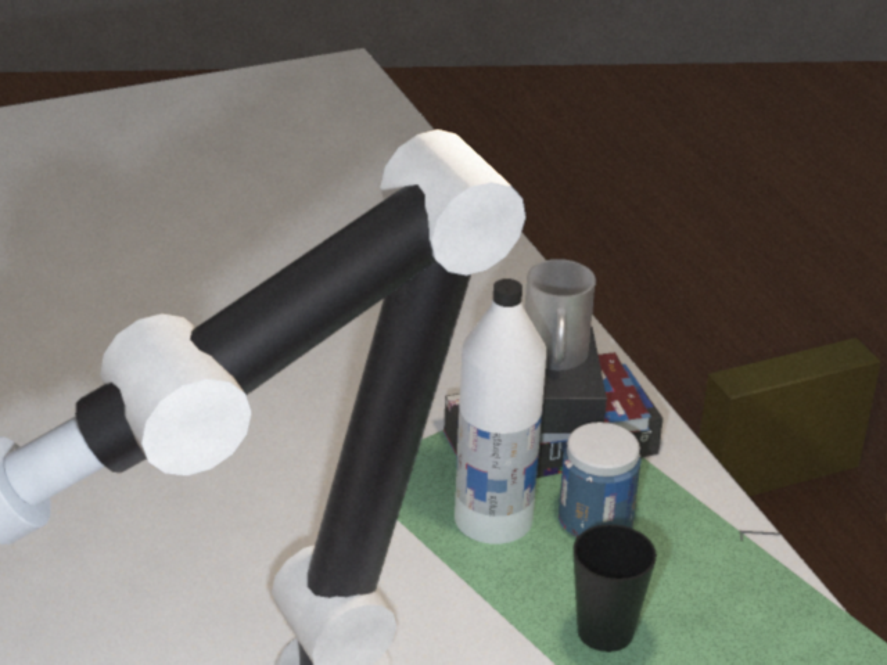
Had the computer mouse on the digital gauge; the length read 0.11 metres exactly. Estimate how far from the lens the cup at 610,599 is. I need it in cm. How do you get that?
Real span: about 12.8 cm
Endpoints: (614, 524), (614, 650)
Span in pixels = 650 - 524 = 126 px
Focal length: about 1790 px
Distance = focal length * real span / span in pixels = 1790 * 12.8 / 126 = 181.8 cm
